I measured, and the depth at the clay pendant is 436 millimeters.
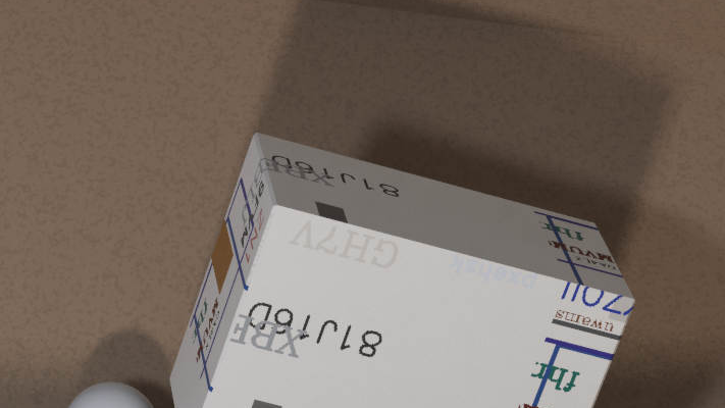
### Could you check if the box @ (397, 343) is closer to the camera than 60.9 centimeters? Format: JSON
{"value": false}

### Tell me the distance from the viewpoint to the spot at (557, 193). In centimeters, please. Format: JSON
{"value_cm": 88.8}

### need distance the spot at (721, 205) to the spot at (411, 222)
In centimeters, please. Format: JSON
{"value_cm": 14.2}

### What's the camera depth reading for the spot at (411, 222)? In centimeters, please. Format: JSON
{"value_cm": 78.1}

